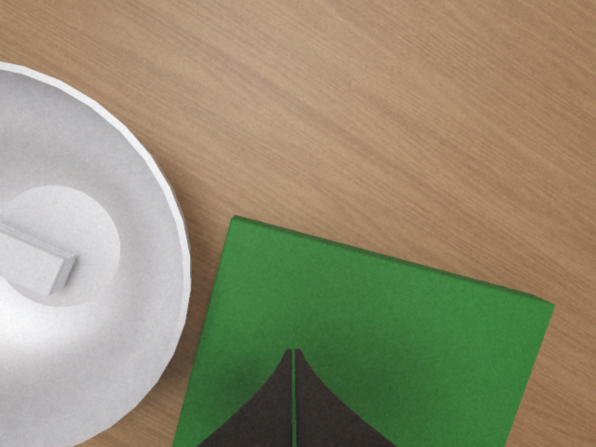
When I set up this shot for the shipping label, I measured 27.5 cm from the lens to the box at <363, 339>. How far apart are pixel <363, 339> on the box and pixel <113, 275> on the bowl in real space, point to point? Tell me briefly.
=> From pixel <363, 339> on the box to pixel <113, 275> on the bowl it is 18.5 cm.
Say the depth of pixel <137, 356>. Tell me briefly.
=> In camera coordinates, pixel <137, 356> has a depth of 25.6 cm.
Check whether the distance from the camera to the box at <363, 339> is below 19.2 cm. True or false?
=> False
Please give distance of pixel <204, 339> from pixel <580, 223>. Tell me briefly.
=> Taking depth into account, pixel <204, 339> and pixel <580, 223> are 29.5 cm apart.
